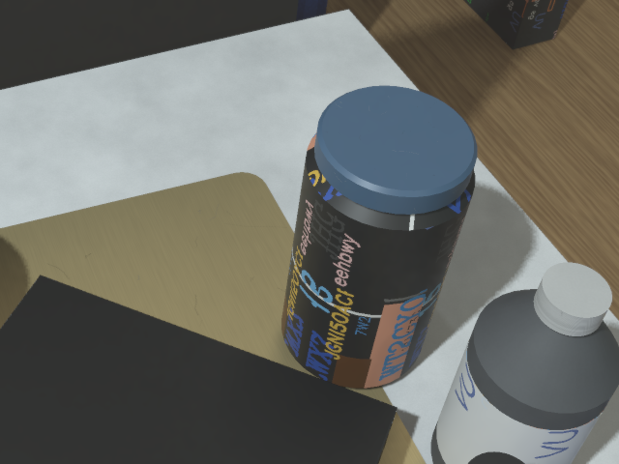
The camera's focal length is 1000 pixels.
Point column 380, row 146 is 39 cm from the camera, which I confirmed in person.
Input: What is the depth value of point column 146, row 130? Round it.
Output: 57 cm
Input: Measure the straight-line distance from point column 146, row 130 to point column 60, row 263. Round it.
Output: 11 cm
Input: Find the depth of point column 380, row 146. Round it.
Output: 39 cm
